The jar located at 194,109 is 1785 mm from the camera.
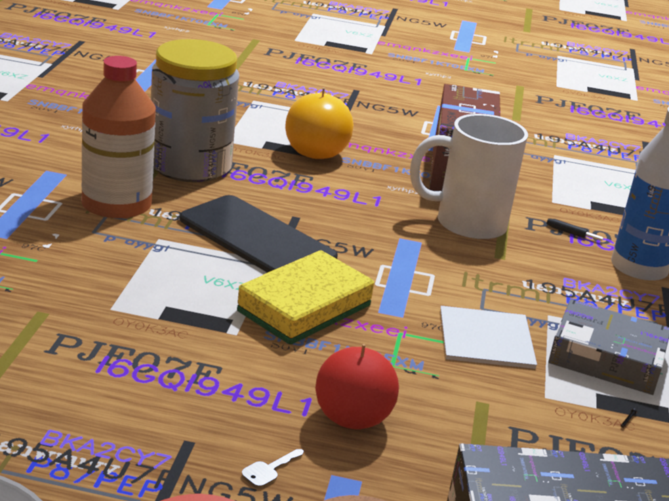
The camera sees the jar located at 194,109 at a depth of 1785 mm.
